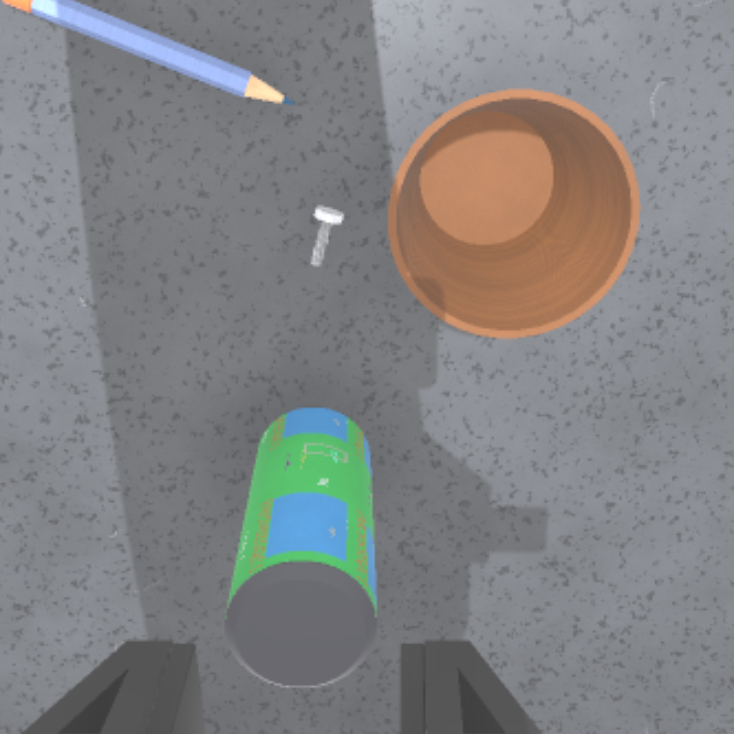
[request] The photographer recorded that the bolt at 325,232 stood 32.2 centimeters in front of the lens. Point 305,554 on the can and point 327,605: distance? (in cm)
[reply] It comes to 1.5 cm.
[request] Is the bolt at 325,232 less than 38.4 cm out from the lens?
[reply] Yes
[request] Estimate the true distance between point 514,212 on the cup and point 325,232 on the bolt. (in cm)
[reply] 6.5 cm
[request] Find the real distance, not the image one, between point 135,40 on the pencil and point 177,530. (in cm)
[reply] It comes to 18.1 cm.
